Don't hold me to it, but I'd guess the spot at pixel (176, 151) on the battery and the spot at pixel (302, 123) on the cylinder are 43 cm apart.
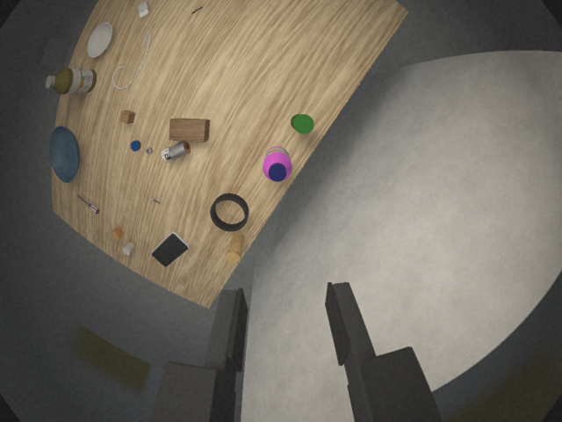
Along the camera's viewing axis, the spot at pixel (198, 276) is 59.9 cm out.
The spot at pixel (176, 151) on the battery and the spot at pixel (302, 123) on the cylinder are 27 cm apart.
